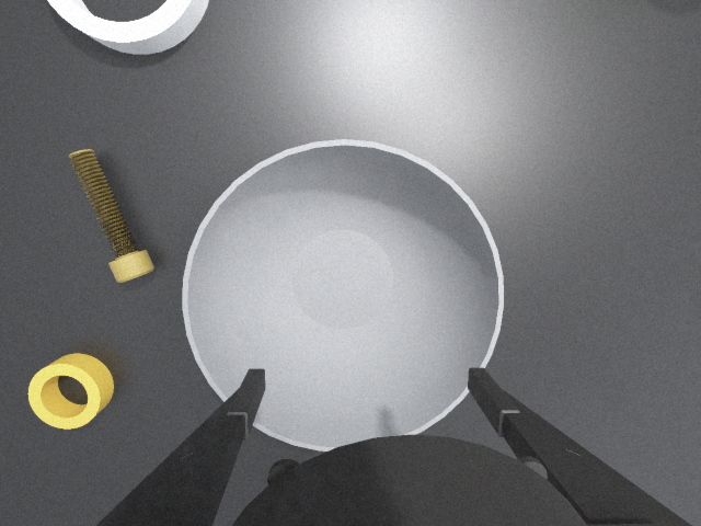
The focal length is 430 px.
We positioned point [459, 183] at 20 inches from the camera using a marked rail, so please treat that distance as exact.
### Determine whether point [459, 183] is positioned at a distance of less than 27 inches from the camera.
yes

